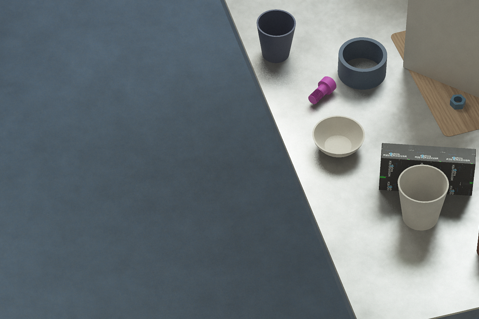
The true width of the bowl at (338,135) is 0.08m.
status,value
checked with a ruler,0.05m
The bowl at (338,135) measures 0.05m across.
